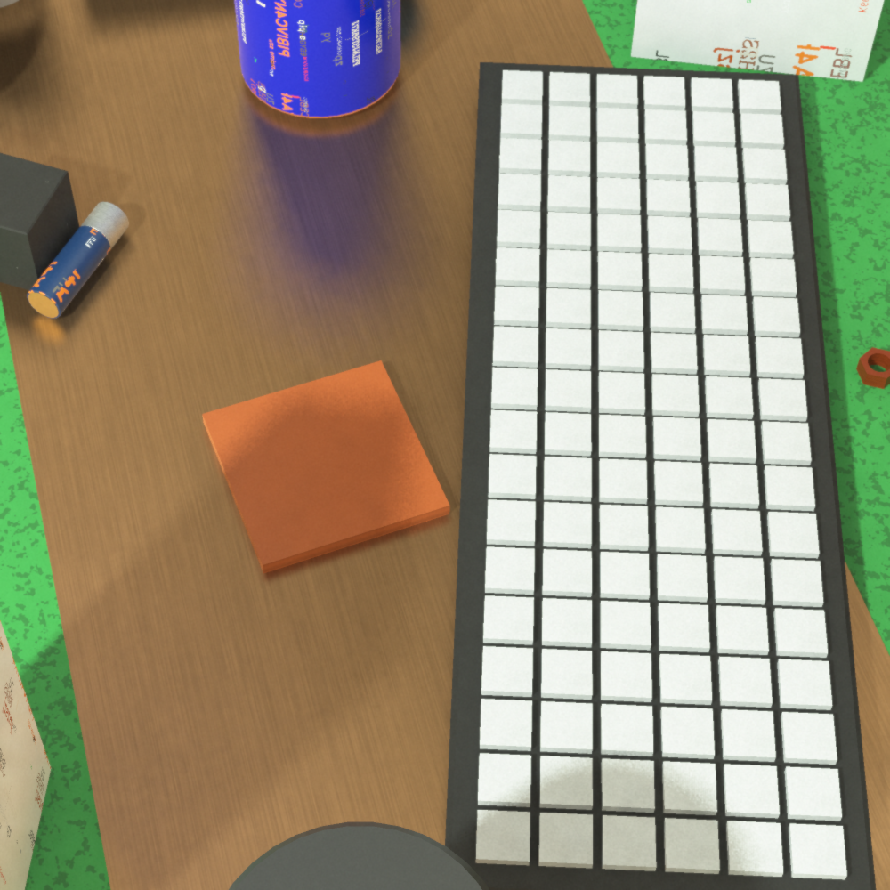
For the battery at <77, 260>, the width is 0.014m.
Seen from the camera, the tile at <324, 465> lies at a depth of 0.668m.
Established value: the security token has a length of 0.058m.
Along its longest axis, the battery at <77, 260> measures 0.052m.
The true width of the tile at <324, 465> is 0.068m.
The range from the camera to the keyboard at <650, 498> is 0.652m.
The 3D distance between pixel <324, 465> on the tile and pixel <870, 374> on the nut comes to 0.202m.
